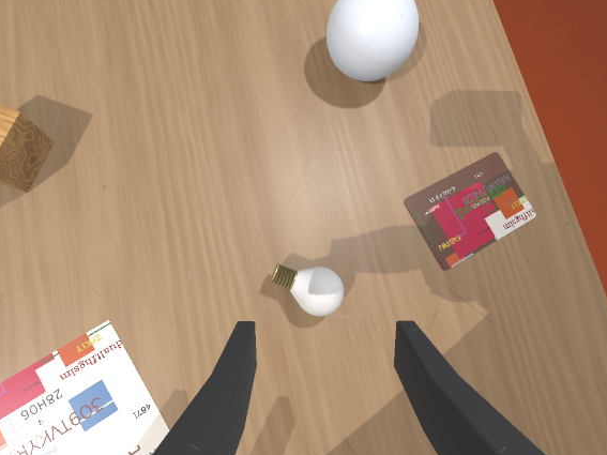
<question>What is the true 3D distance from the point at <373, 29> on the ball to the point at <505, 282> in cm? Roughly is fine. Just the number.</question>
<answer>18</answer>
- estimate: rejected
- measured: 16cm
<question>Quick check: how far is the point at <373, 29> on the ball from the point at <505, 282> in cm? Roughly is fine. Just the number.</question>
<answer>16</answer>
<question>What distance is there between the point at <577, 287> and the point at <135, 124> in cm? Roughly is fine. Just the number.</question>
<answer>28</answer>
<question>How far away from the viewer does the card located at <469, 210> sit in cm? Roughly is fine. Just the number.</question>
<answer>21</answer>
